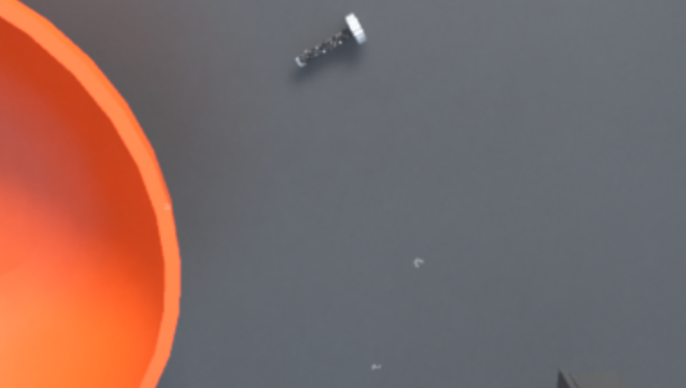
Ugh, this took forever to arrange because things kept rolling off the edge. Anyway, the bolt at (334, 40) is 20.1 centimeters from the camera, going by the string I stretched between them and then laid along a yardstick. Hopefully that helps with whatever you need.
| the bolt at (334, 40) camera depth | 20.1 centimeters |
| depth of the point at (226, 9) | 20.2 centimeters |
